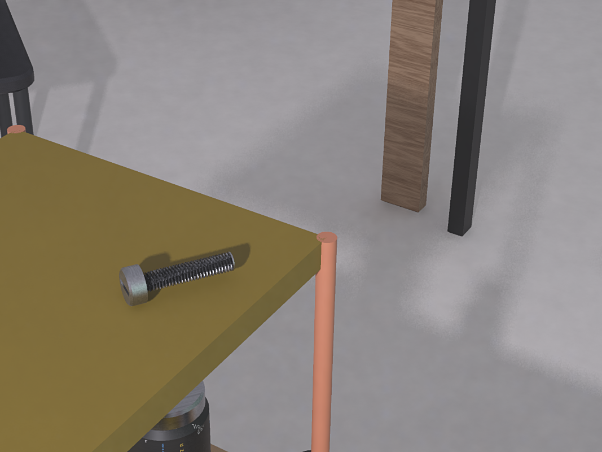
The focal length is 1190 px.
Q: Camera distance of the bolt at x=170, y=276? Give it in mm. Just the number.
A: 568
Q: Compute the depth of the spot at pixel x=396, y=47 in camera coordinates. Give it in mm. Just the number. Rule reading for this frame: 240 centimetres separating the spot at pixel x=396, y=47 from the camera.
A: 2400
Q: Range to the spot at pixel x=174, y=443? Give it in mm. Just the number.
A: 811
